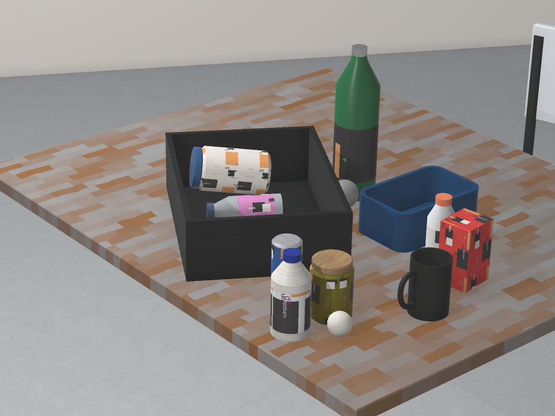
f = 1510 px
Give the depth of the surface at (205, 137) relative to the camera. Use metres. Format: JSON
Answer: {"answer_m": 3.01}
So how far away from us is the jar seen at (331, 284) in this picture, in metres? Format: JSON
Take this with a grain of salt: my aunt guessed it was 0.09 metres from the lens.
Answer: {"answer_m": 2.52}
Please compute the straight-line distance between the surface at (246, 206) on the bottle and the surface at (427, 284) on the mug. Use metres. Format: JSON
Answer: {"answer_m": 0.47}
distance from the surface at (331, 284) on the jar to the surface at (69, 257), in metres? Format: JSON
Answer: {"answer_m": 2.16}
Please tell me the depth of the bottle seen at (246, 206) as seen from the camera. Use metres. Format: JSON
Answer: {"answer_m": 2.88}
